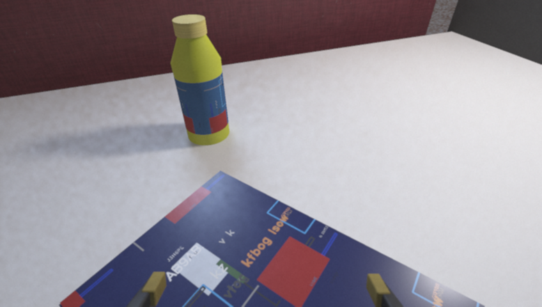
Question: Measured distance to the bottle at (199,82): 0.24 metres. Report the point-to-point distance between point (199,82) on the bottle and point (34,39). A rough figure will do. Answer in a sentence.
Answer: The vector from point (199,82) on the bottle to point (34,39) has a length of 0.31 metres.

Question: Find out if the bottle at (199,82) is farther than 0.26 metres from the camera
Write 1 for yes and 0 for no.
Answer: 0

